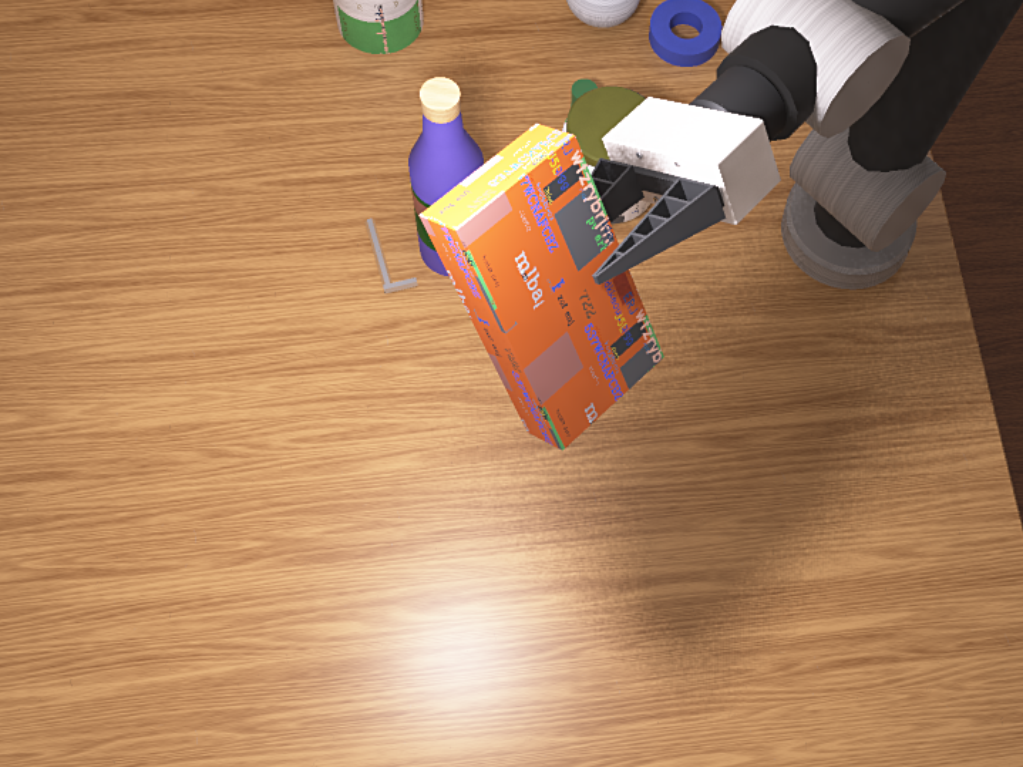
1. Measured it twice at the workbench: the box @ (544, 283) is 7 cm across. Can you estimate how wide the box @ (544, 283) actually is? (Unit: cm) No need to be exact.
7 cm
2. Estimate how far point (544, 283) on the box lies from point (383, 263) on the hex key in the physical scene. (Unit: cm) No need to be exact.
33 cm
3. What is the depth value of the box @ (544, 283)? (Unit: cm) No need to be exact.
68 cm
